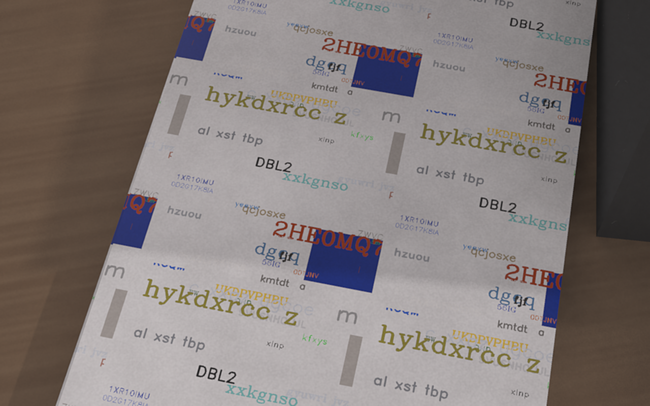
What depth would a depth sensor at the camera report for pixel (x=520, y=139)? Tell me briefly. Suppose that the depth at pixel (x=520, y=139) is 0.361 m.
The camera sees pixel (x=520, y=139) at a depth of 0.361 m.
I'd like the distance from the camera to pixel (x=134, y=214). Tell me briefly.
The distance from the camera to pixel (x=134, y=214) is 0.349 m.
